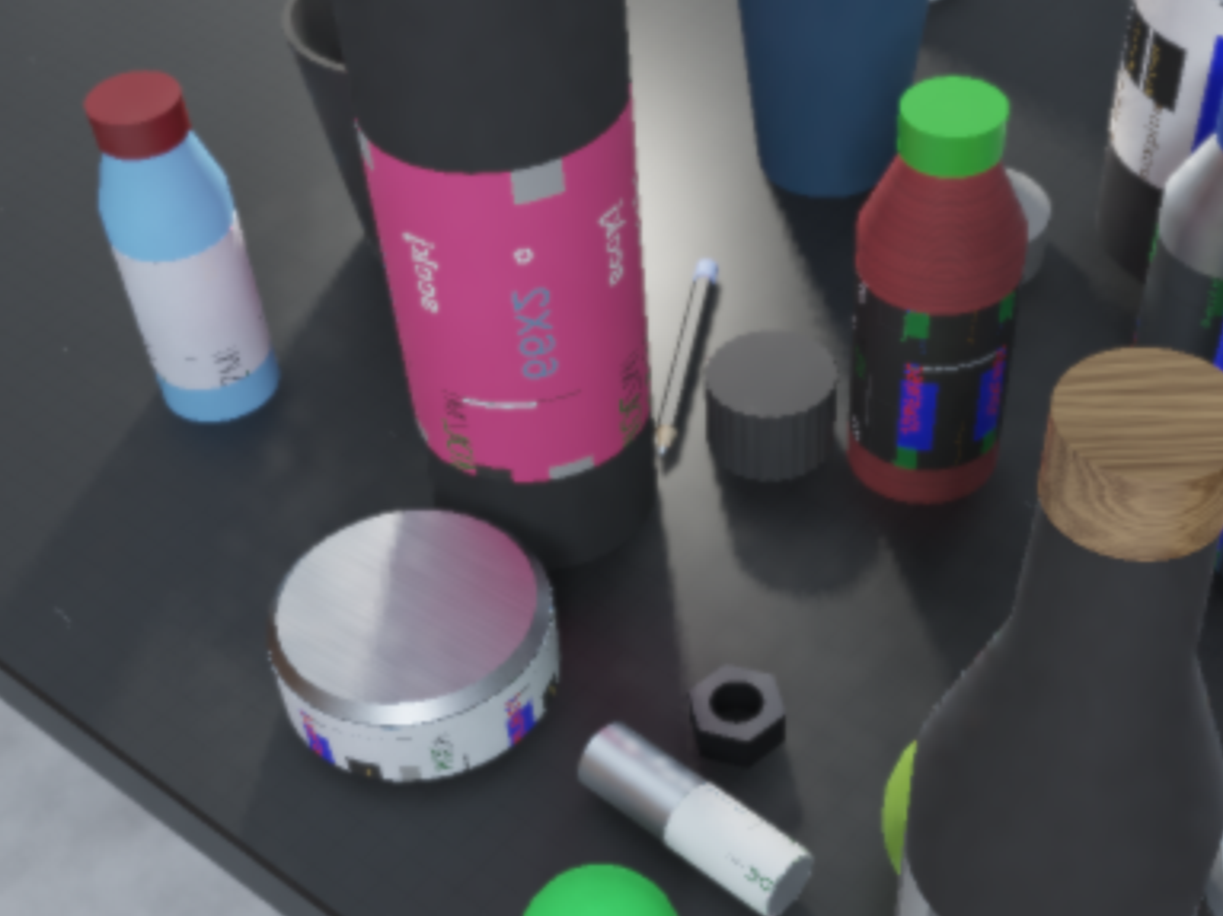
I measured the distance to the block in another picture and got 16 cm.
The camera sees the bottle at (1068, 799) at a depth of 30.6 cm.
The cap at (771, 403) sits 57.1 cm from the camera.
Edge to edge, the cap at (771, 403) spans 4.2 cm.
